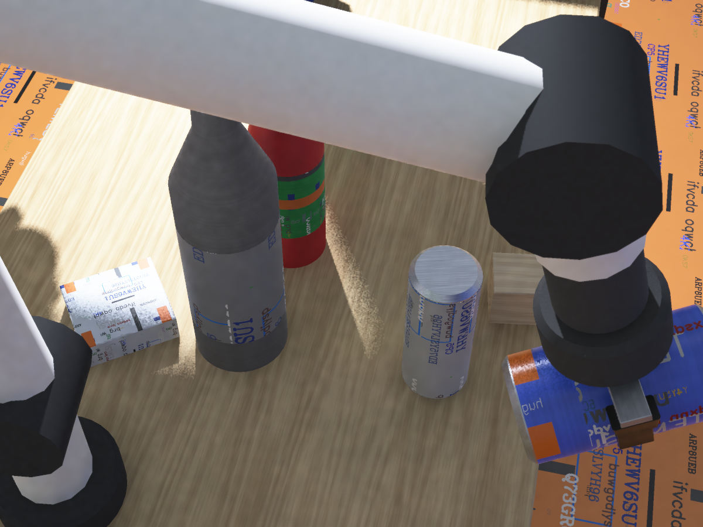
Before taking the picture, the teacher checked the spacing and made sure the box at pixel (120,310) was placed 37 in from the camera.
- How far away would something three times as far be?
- 111 in
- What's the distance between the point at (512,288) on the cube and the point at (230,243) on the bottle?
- About 10.4 in
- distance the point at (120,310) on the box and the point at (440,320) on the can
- About 11.3 in
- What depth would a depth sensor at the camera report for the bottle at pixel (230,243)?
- About 31.6 in
